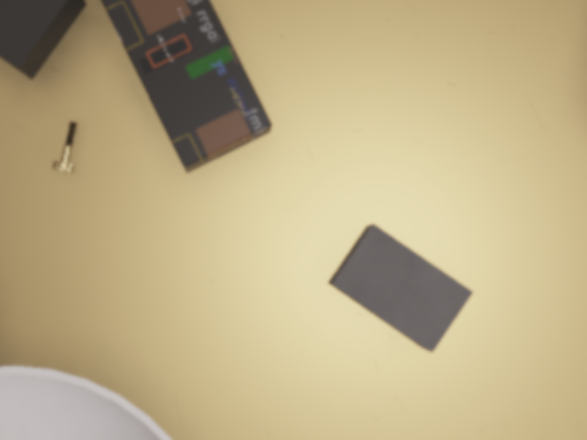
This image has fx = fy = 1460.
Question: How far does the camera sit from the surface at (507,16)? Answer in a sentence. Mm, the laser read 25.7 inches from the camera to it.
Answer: It's 25.7 inches away.

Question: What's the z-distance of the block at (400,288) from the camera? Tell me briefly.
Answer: 24.1 inches.

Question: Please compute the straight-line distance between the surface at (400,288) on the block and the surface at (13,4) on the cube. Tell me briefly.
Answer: 7.9 inches

